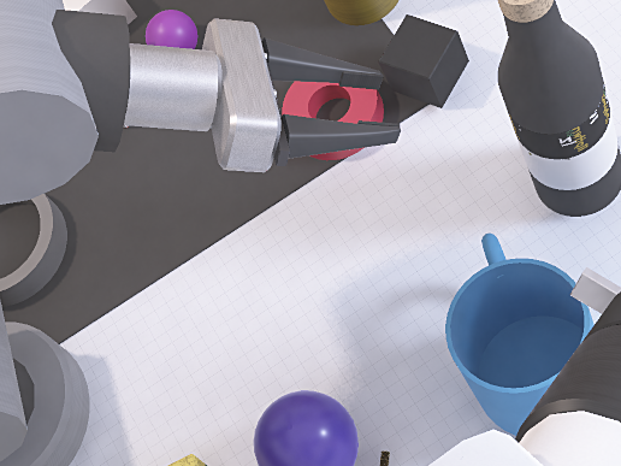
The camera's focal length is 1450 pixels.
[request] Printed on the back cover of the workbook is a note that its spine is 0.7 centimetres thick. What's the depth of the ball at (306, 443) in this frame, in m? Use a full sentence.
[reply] The camera is separated from the ball at (306, 443) by 0.889 meters.
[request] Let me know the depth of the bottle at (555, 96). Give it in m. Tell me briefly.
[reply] The depth of the bottle at (555, 96) is 0.841 meters.
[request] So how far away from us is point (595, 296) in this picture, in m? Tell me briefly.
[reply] The distance from the camera to point (595, 296) is 0.604 meters.
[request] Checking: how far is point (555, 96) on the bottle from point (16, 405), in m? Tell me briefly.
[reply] Straight-line distance, point (555, 96) on the bottle to point (16, 405): 0.385 meters.
